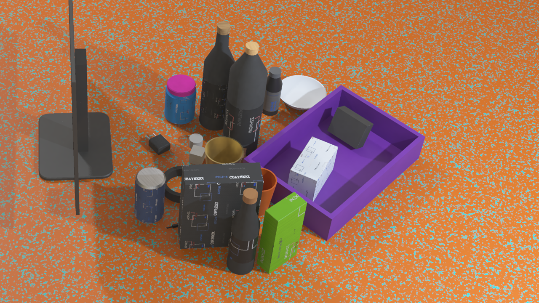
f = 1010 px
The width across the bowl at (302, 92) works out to 0.4 feet.
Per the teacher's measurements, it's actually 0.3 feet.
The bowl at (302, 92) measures 0.3 feet across.
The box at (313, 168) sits 6 feet from the camera.
